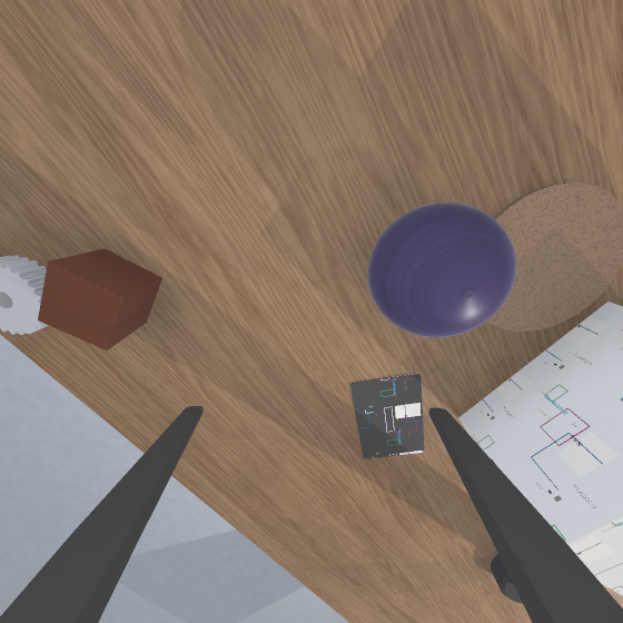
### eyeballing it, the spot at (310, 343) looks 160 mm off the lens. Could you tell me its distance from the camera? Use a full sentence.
The distance between the lens and the spot at (310, 343) is 190 mm.

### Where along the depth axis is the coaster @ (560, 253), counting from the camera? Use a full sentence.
The range from the camera to the coaster @ (560, 253) is 157 mm.

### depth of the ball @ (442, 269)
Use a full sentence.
The ball @ (442, 269) sits 102 mm from the camera.

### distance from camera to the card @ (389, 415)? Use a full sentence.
The card @ (389, 415) is at a depth of 214 mm.

